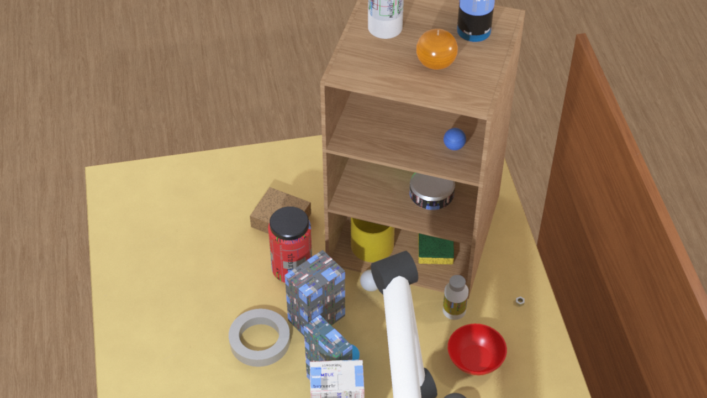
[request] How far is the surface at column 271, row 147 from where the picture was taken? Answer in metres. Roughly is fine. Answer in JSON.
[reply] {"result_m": 2.6}
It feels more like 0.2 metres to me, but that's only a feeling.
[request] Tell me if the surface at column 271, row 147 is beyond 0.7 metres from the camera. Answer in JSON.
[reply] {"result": true}
